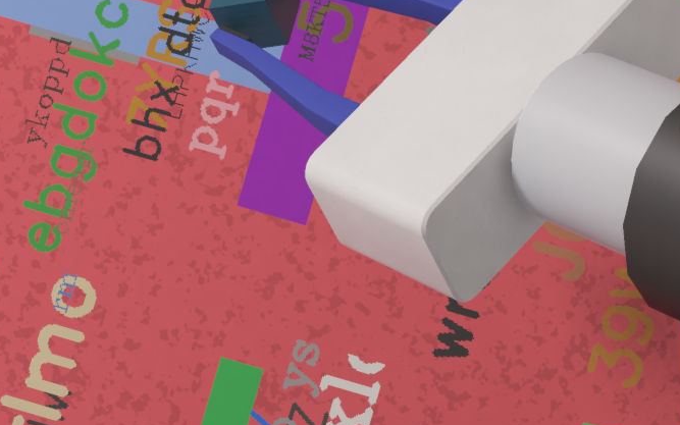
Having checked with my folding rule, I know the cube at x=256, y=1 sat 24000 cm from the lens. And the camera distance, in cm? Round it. That 24000 cm doesn't fit this picture. I'd estimate 100 cm.
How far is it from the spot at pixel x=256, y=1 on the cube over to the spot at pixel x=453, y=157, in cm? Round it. 14 cm
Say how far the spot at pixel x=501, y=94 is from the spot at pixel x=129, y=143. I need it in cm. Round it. 30 cm
